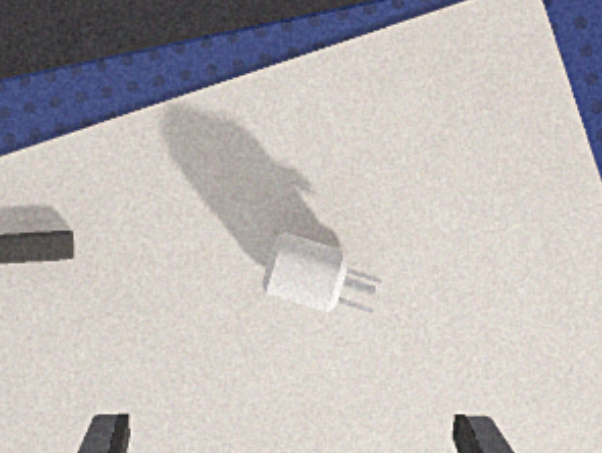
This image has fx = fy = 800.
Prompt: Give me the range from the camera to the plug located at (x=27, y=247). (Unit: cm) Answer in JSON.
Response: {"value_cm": 34.9}

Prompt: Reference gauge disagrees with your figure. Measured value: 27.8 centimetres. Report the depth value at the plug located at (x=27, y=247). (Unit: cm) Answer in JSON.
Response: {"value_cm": 27.8}

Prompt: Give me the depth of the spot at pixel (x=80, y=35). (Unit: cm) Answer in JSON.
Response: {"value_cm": 93.5}

